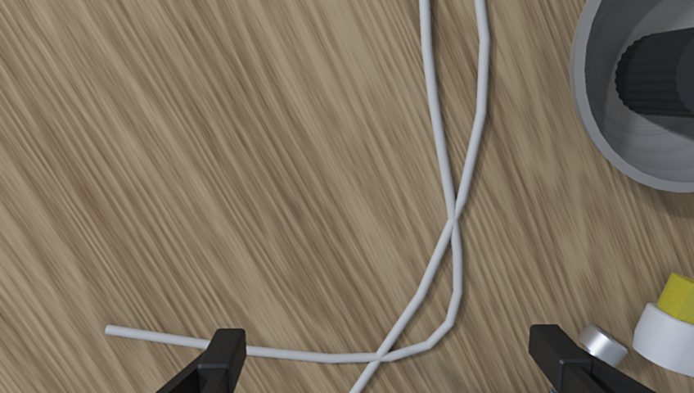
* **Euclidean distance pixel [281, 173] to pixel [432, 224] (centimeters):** 6
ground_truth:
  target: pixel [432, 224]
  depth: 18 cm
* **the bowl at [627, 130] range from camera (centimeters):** 17
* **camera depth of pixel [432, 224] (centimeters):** 18
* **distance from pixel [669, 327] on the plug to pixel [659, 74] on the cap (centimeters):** 9
